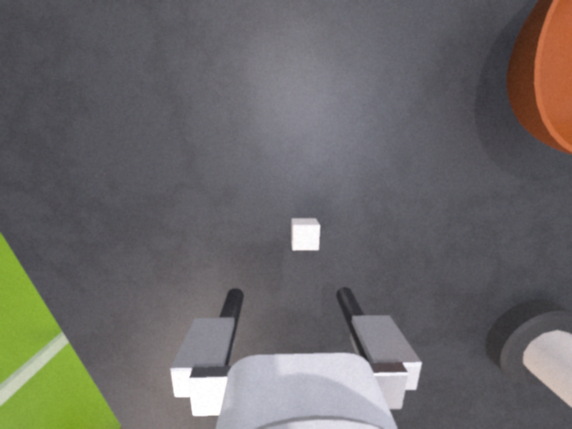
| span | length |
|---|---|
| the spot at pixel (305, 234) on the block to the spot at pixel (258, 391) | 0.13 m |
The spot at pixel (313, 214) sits 0.224 m from the camera.
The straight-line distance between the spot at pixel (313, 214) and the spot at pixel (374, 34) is 0.155 m.
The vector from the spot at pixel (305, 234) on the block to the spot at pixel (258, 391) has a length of 0.13 m.
